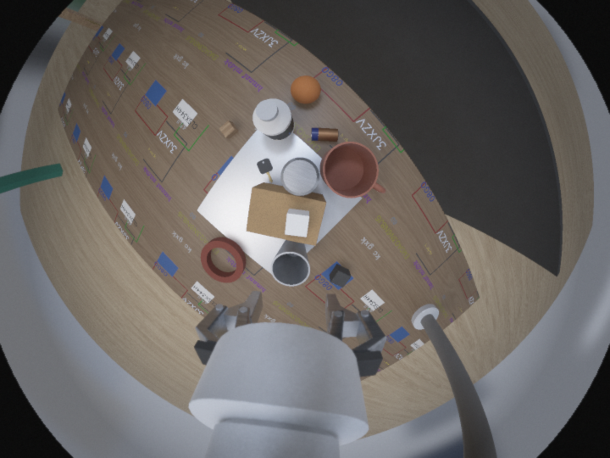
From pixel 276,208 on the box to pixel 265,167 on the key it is 11.3 cm.
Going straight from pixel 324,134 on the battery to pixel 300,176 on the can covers 13.8 cm.
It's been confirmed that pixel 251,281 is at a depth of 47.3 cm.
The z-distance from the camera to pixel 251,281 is 47.3 cm.
